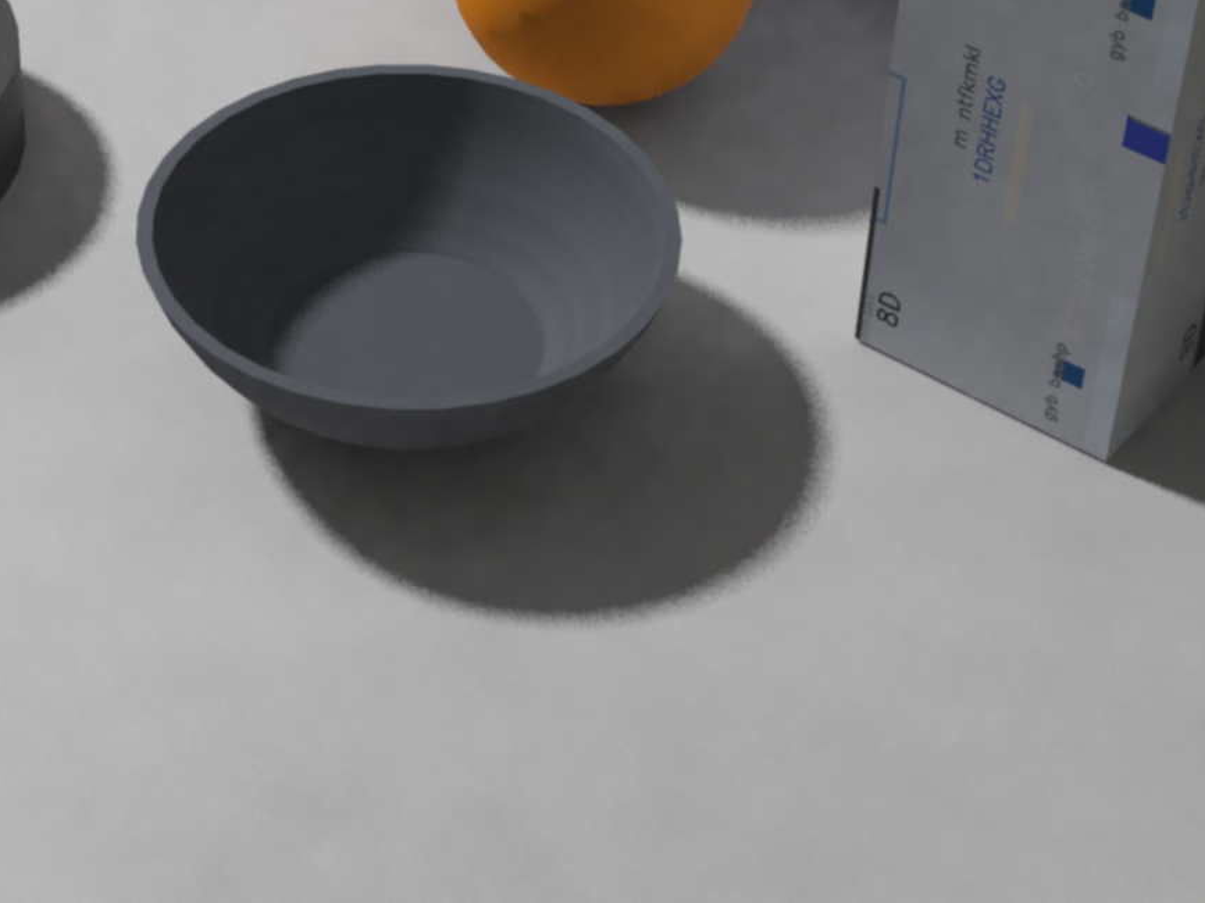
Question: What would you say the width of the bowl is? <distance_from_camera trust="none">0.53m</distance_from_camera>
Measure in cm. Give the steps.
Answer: Depth: about 63.3 cm
Opposite edges: (139, 257), (678, 257)
Size in pixels = 678 - 139 = 539 px
Focal length: about 3460 px
True size = depth * size in pixels / focal length = 63.3 * 539 / 3460 = 9.9 cm
